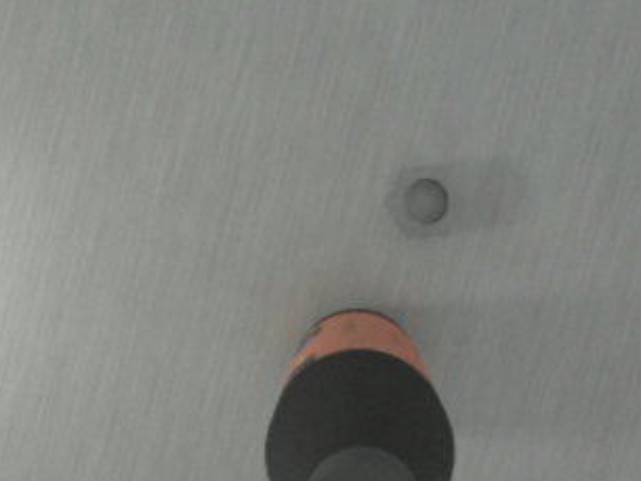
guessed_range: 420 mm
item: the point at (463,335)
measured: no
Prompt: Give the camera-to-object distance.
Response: 370 mm

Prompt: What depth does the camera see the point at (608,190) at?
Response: 365 mm

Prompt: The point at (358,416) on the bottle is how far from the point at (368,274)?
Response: 157 mm

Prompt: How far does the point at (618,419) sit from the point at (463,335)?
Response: 84 mm

